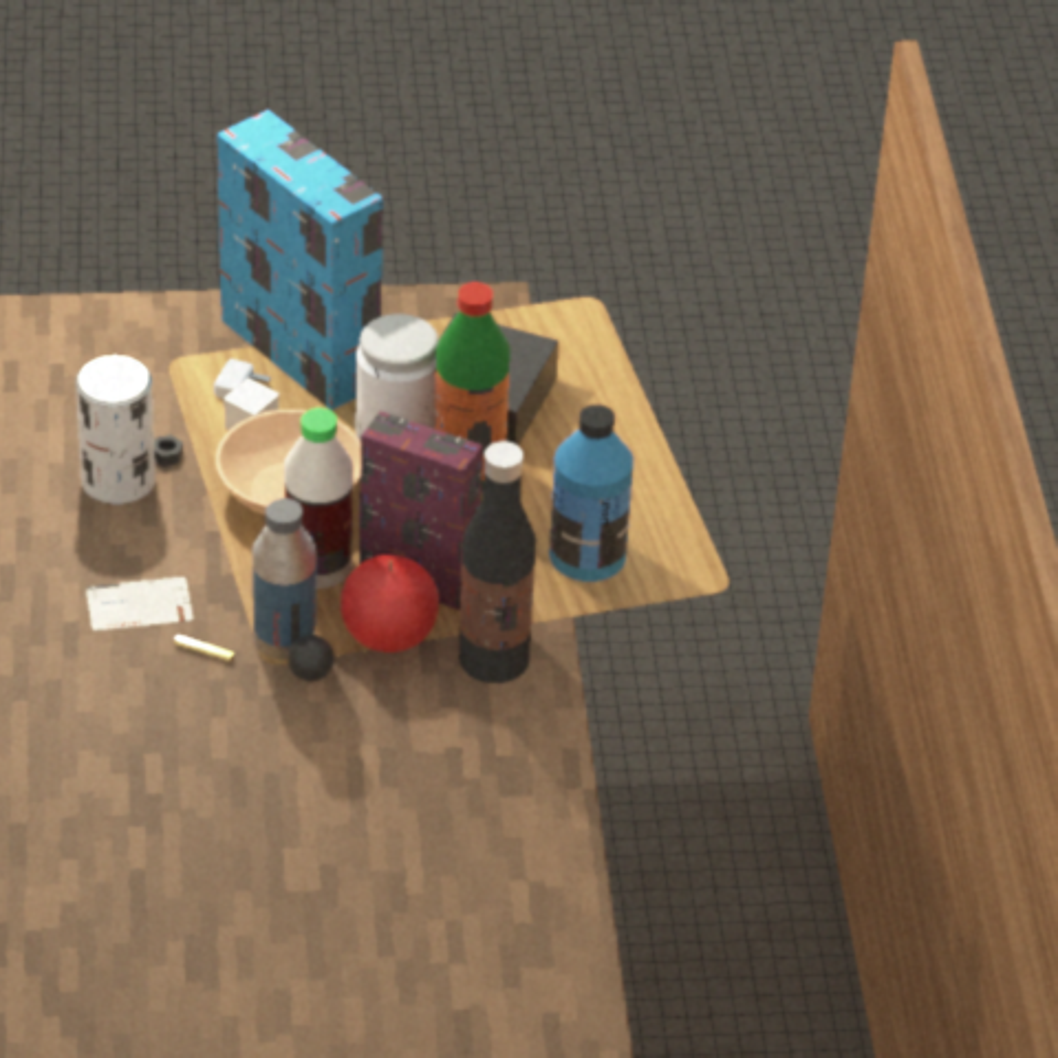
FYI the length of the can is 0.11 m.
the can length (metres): 0.11
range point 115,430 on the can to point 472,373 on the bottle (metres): 0.26
